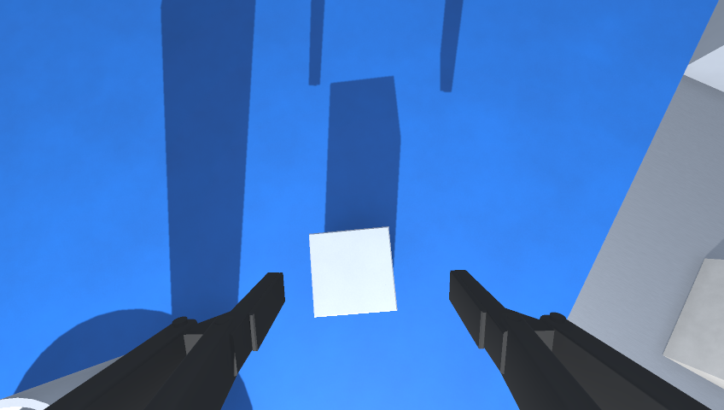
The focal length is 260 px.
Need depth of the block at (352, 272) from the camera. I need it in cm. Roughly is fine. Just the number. 15
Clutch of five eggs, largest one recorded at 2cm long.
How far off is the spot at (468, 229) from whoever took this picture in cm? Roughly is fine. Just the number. 20
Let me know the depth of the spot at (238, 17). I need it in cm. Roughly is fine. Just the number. 24
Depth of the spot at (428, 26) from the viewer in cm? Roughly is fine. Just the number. 22
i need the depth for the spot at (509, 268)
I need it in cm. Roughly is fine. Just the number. 20
